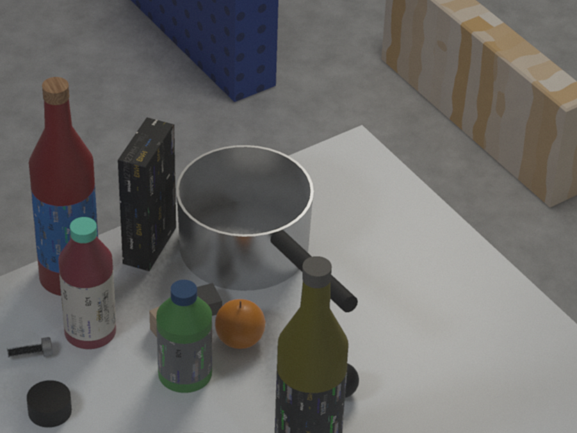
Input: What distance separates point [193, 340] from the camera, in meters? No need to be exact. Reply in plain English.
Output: 2.1 meters from the camera.
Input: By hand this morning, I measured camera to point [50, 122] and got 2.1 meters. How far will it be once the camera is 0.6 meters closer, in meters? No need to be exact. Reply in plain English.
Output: That comes to 1.5 meters.
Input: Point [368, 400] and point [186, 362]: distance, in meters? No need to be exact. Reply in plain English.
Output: I get 0.2 meters.
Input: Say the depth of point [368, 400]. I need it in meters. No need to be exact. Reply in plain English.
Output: Depth: 2.1 meters.
